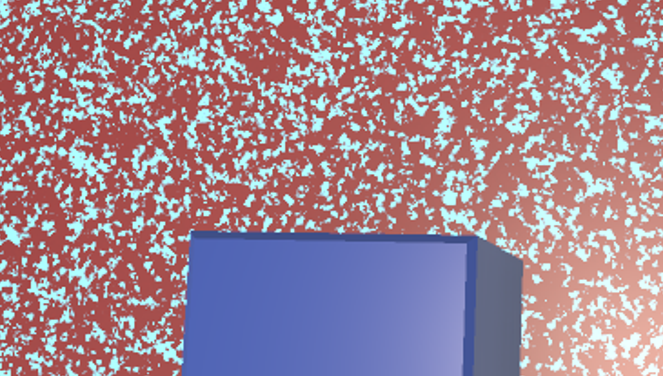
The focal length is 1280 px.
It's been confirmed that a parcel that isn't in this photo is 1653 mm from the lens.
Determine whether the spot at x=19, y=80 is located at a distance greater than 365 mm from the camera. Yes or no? No
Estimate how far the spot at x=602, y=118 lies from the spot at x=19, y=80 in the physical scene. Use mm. 113
